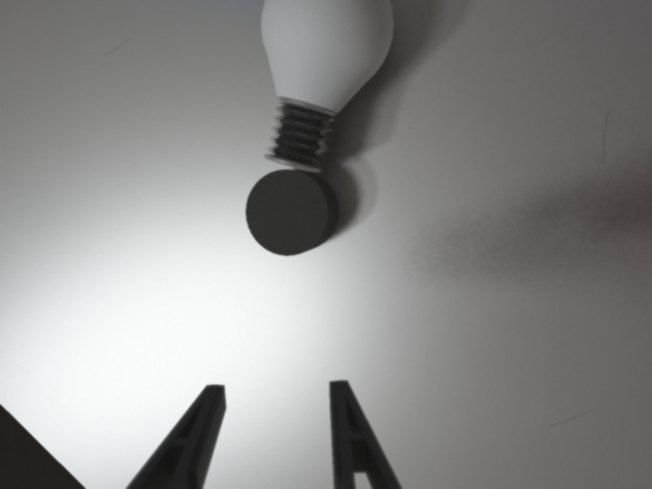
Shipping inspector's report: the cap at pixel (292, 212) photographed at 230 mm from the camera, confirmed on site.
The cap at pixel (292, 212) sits 230 mm from the camera.
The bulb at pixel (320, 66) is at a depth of 197 mm.
